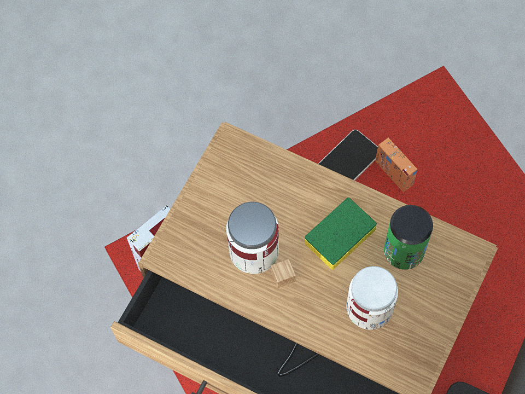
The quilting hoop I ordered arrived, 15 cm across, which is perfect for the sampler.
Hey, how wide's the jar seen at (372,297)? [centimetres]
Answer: About 7 cm.
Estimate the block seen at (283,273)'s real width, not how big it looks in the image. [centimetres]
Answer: That'd be about 3 cm.
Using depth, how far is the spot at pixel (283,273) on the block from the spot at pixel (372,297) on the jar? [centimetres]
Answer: The distance is about 17 cm.
